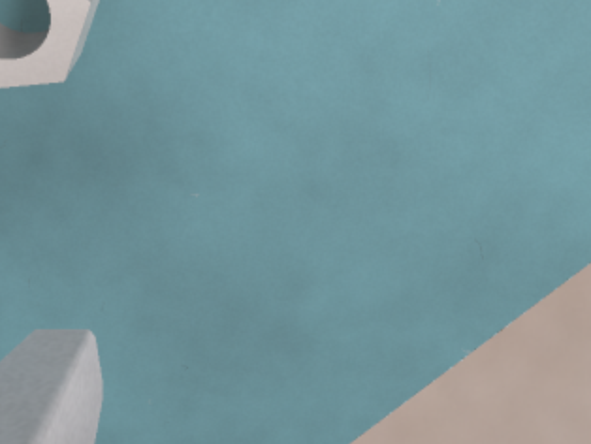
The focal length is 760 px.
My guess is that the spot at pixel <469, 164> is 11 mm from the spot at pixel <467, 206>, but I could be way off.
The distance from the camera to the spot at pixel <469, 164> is 191 mm.
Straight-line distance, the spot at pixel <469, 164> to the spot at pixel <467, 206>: 12 mm.
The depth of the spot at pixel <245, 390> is 231 mm.
